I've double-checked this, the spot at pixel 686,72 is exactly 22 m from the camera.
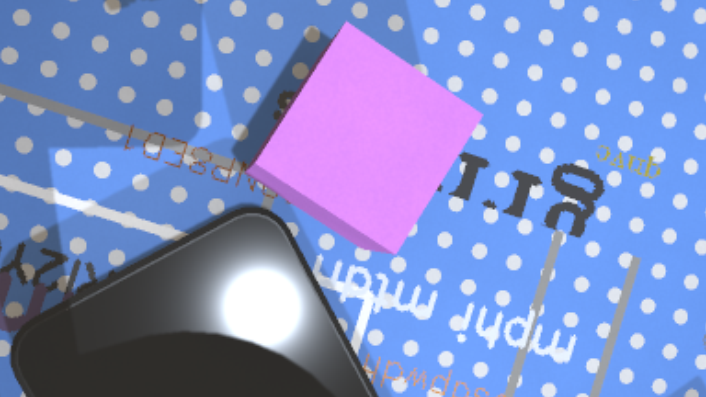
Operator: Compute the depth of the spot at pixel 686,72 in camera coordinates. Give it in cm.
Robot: About 21.7 cm, going by the photo. Is 22 m a typo?
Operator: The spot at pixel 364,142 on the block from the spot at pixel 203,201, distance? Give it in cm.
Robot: 4.7 cm
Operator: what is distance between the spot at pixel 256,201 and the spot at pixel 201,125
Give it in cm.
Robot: 2.1 cm
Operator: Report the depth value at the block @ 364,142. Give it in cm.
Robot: 16.8 cm
